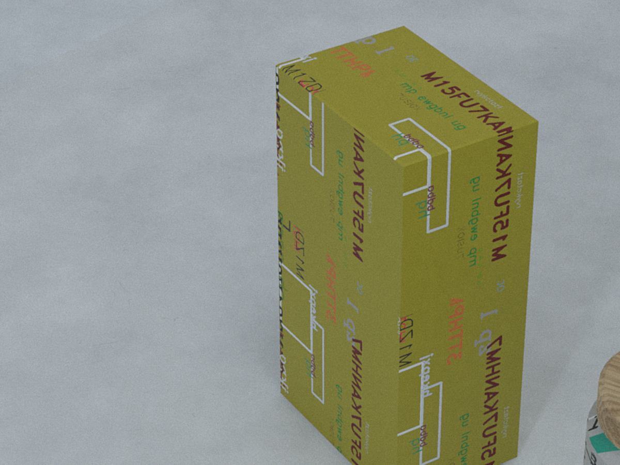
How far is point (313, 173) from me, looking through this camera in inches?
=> 33
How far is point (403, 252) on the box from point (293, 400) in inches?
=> 5.8
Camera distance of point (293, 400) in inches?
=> 36.2
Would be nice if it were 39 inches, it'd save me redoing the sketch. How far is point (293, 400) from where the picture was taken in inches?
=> 36.2
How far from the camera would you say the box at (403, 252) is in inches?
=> 31.3
